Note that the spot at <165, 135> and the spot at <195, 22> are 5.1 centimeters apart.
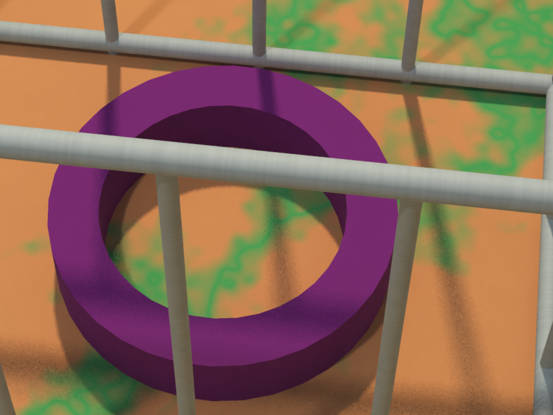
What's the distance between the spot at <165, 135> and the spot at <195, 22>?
5.1 centimeters.
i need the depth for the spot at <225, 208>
~47.6 centimeters.
